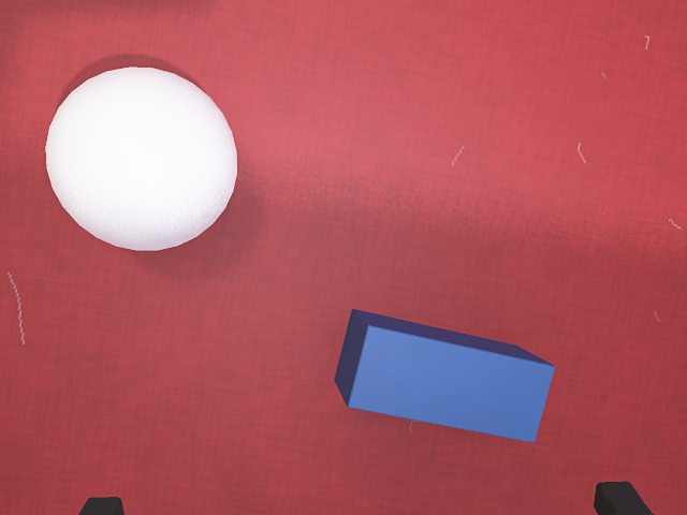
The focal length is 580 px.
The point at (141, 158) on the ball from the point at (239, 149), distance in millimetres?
62 millimetres.
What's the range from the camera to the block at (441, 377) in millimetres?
201 millimetres.
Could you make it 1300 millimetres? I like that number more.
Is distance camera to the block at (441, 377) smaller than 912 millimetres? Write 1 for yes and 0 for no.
1
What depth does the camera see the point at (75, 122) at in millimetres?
156 millimetres.
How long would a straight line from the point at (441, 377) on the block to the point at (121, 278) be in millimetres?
120 millimetres.
